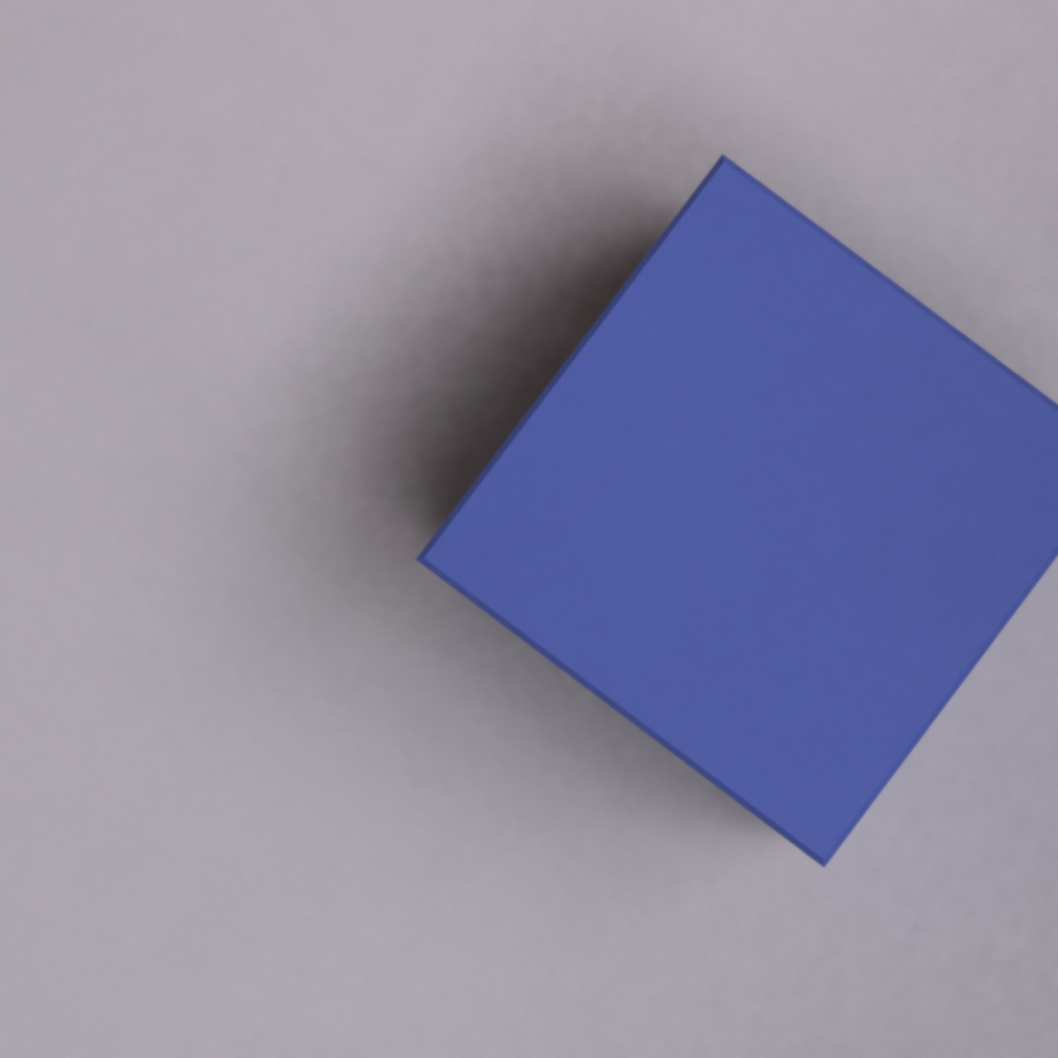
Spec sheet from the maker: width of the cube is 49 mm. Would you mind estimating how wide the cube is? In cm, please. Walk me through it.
Actual span = 4.9 cm (given)
There's nothing to calculate: the width is 4.9 cm.
